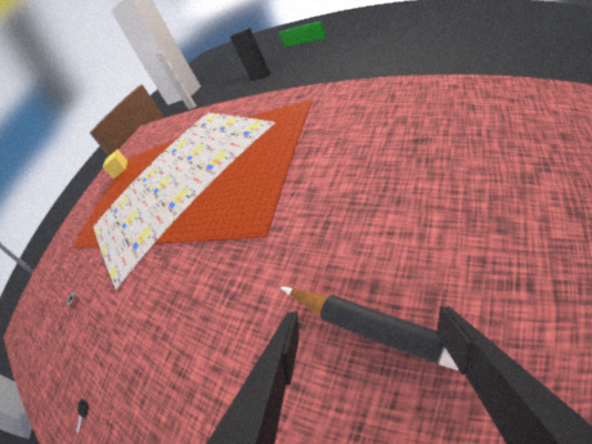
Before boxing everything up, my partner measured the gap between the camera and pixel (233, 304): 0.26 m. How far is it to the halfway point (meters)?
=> Going by the figure you gave, it's 0.13 m.
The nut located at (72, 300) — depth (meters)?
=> That's 0.36 m.
